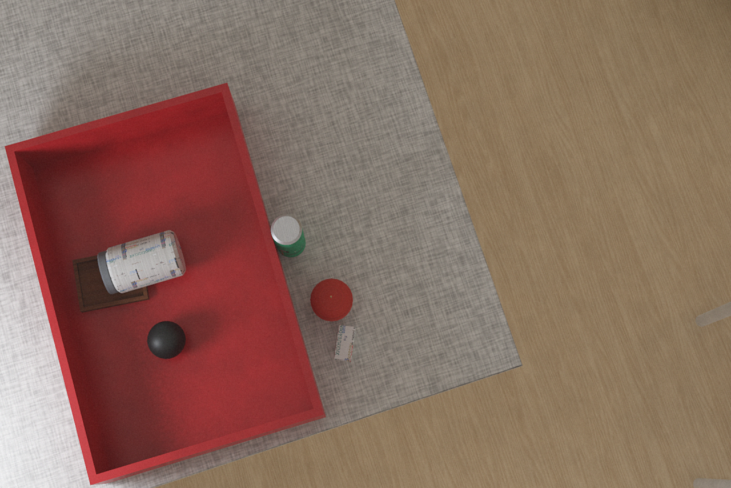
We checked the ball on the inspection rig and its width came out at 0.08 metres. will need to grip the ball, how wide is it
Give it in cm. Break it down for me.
True size ≈ 8.0 cm (your figure)
Answer: 8.0 cm
